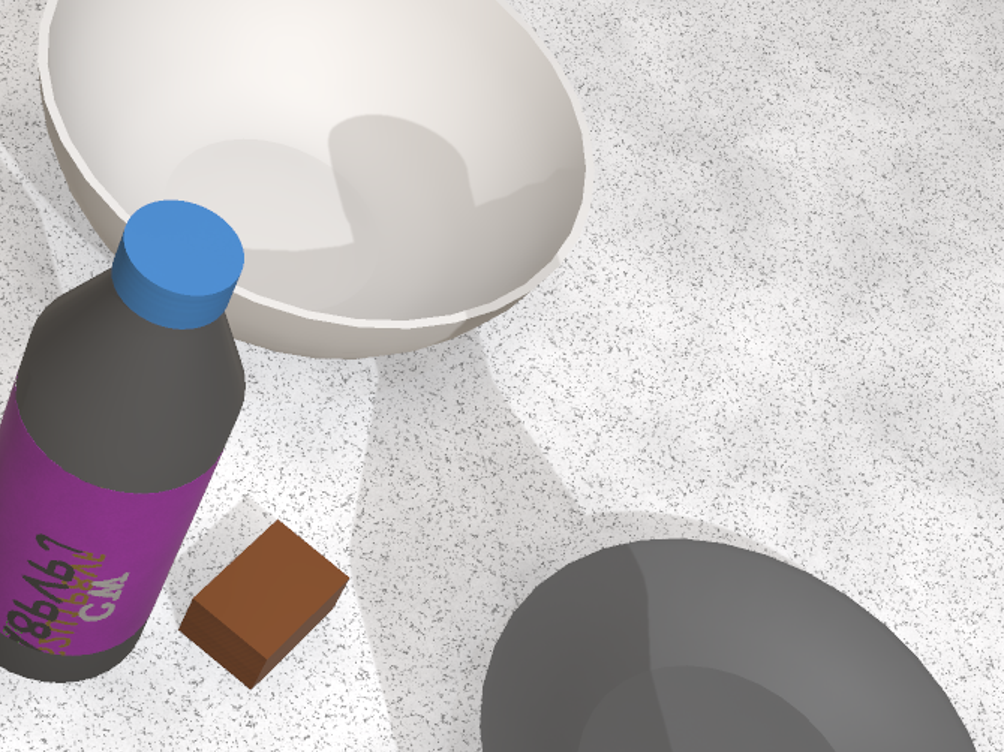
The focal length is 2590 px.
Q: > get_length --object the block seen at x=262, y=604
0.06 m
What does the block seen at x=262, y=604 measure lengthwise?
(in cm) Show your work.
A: Physical size ≈ 6.0 cm (as stated)
Answer: 6.0 cm
